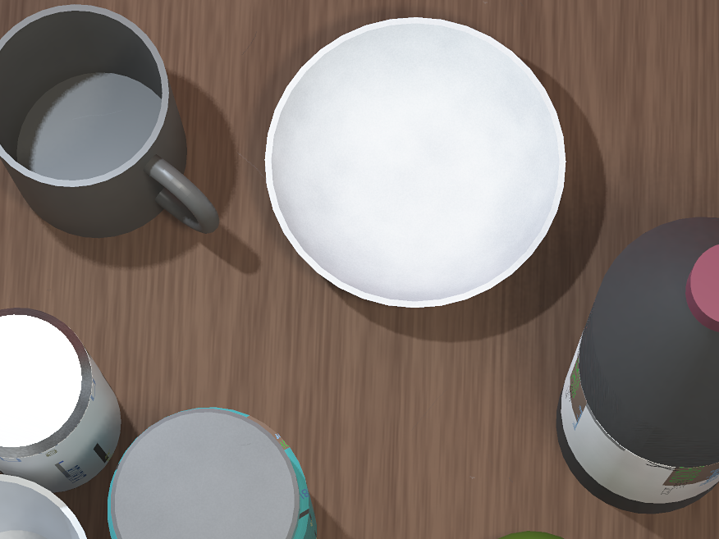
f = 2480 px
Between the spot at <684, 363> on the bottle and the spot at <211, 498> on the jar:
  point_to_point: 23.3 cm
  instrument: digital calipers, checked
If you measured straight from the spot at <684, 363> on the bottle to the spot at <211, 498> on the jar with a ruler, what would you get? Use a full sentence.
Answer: The spot at <684, 363> on the bottle and the spot at <211, 498> on the jar are 23.3 cm apart.
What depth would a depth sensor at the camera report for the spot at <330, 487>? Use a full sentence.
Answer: The camera is separated from the spot at <330, 487> by 118.3 cm.
